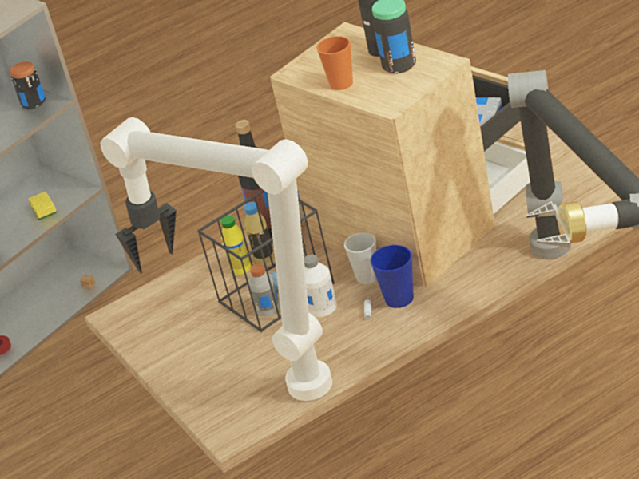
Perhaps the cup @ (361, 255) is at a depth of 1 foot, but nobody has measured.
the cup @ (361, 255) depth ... 11.4 feet
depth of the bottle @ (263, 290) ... 11.4 feet
